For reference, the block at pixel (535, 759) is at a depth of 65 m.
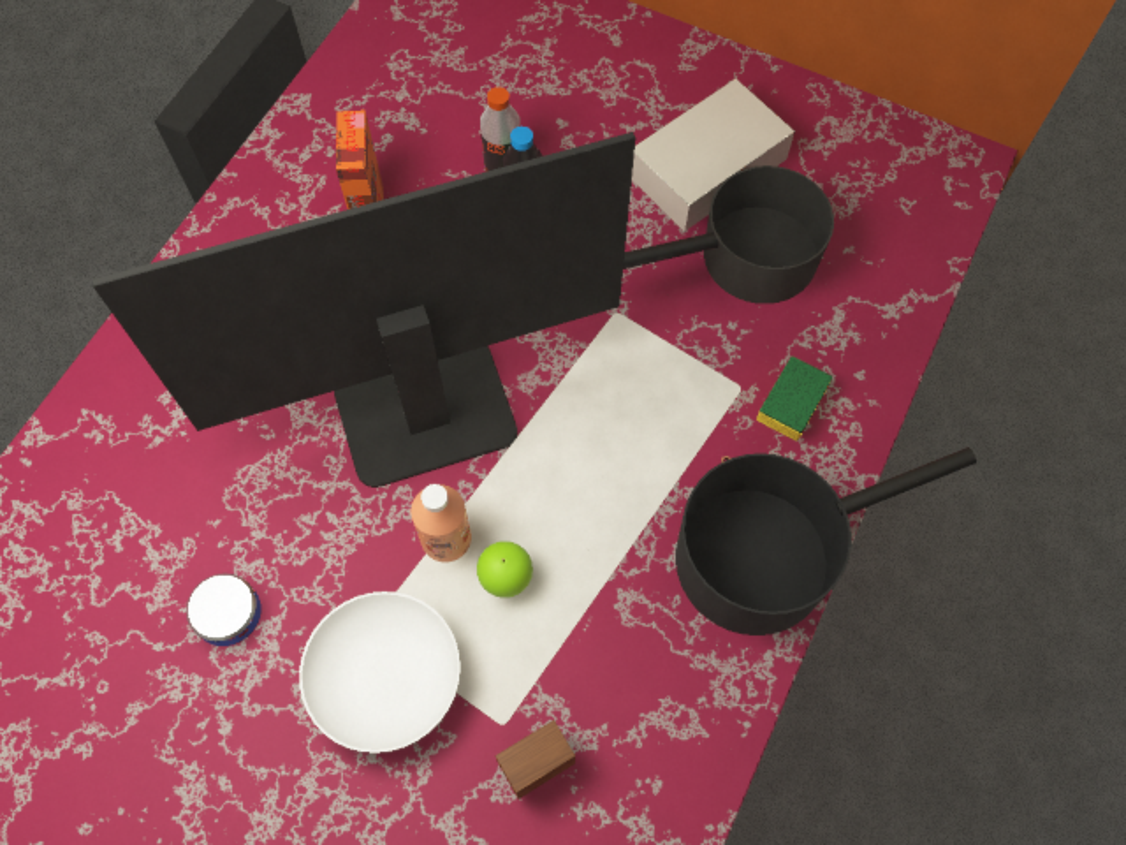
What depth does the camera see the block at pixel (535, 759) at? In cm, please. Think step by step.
65 m can't be right, so I'll go by the picture.
Actual span ~ 5.2 cm
Edges: (523, 738), (548, 779)
Span in pixels = sqrt((548 - 523)**2 + (779 - 738)**2) = 48 px
Focal length ~ 1120 px
Distance from the camera = focal length * actual span / span in pixels = 1120 * 5.2 / 48 = 121.3 cm
